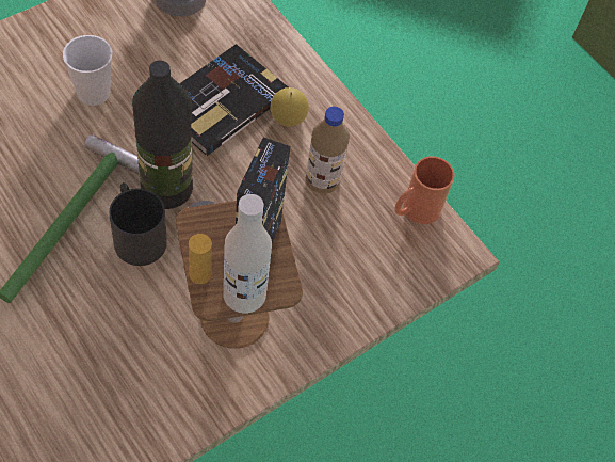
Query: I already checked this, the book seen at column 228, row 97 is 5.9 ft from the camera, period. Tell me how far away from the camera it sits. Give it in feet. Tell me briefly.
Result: I'll go with the given 5.9 ft.
